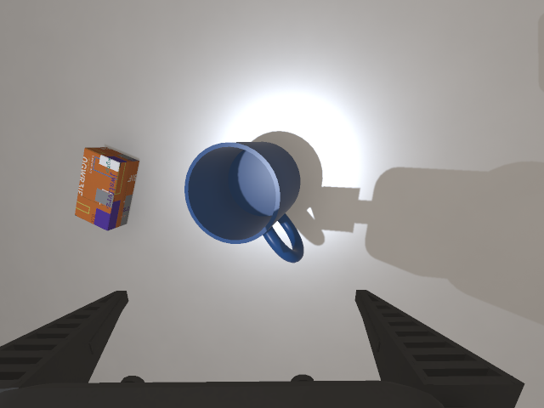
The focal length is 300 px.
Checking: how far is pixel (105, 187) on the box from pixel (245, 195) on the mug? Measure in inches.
6 inches

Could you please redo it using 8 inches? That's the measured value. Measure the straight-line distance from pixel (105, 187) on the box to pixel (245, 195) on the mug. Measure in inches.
8 inches

